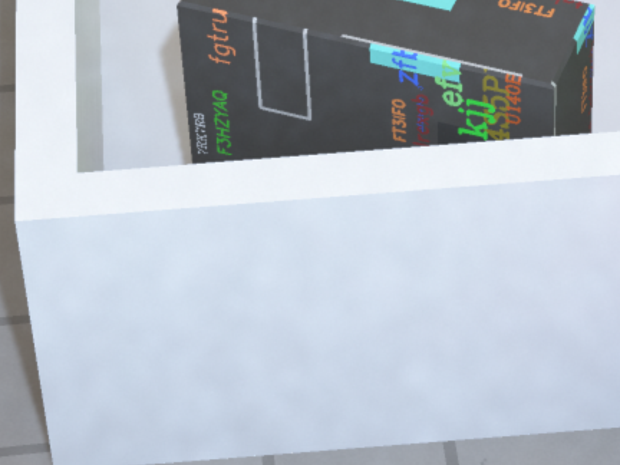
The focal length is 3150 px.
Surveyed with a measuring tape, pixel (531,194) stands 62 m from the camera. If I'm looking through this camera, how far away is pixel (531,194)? I think there's been a mix-up: it looks like 62 cm, not 62 m.
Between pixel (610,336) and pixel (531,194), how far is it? 4.6 cm
